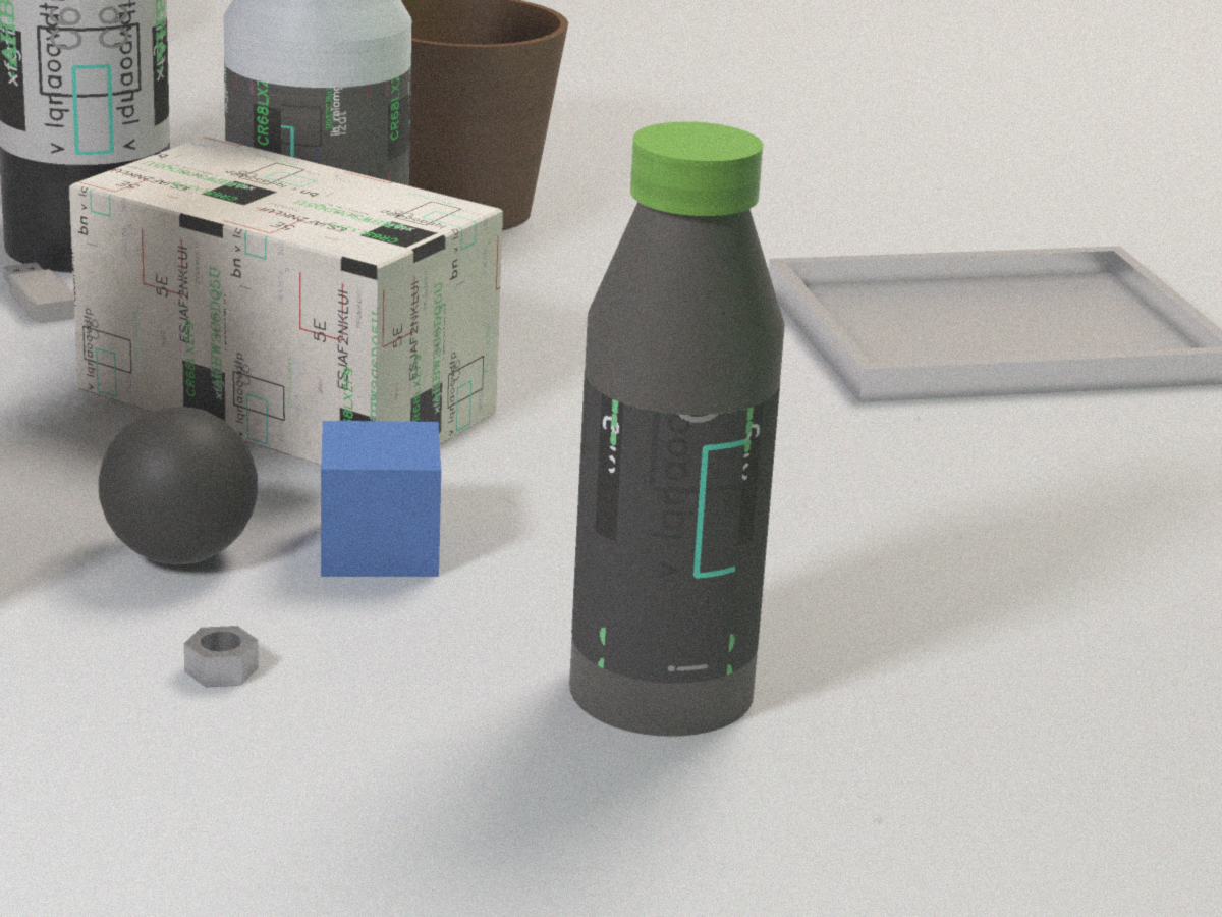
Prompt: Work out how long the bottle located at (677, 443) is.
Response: 149 mm.

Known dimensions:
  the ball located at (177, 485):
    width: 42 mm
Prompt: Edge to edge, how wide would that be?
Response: 42 mm.

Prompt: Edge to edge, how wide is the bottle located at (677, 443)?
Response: 46 mm.

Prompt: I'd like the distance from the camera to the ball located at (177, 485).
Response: 660 mm.

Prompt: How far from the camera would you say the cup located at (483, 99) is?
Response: 913 mm.

